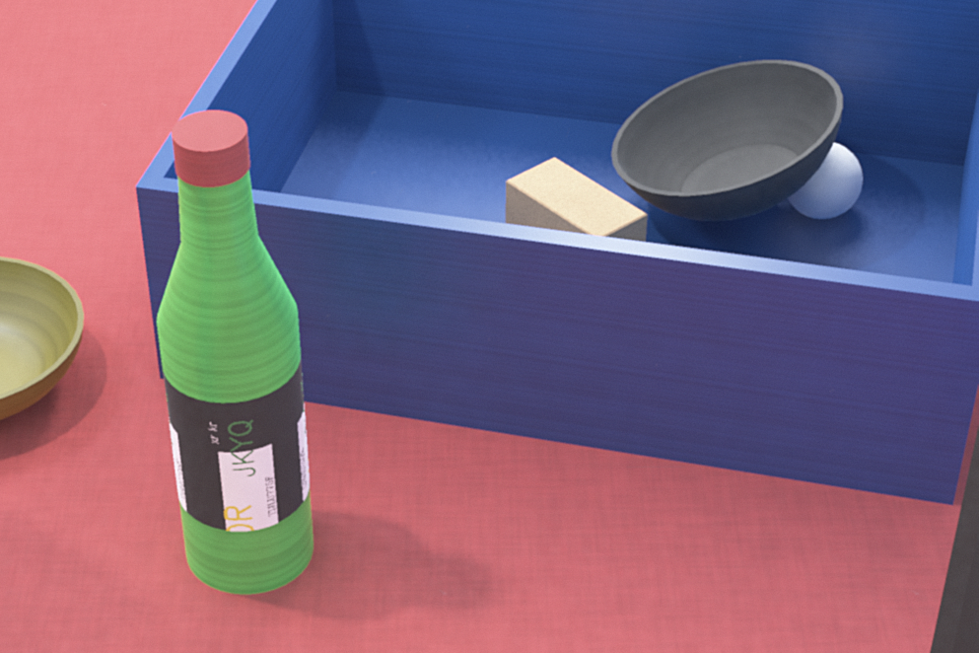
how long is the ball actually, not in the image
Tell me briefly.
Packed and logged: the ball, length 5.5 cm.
5.5 cm end to end.
